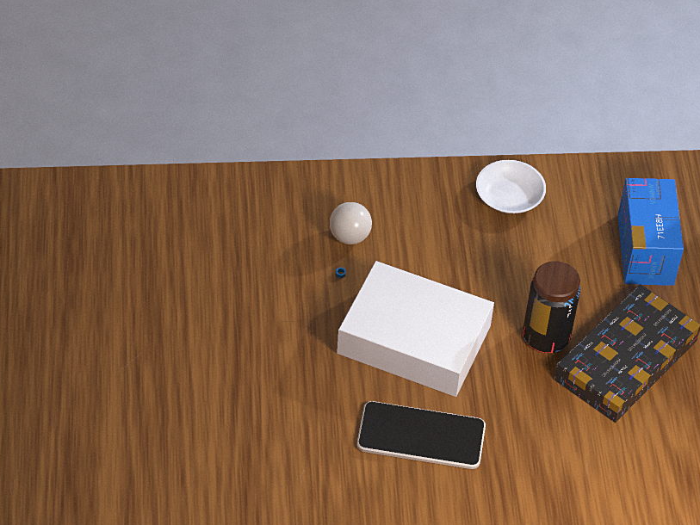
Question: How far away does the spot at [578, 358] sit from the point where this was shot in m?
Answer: 2.66 meters

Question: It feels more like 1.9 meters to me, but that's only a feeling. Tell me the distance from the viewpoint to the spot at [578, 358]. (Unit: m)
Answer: 2.66 meters

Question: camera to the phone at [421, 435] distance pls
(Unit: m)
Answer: 2.61 meters

